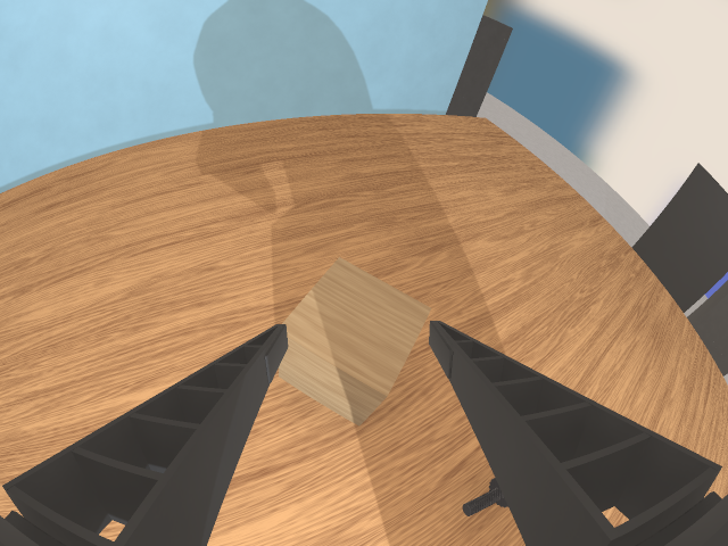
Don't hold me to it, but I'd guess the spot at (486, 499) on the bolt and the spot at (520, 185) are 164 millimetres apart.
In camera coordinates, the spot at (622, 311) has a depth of 339 millimetres.
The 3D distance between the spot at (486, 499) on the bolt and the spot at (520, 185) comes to 459 millimetres.
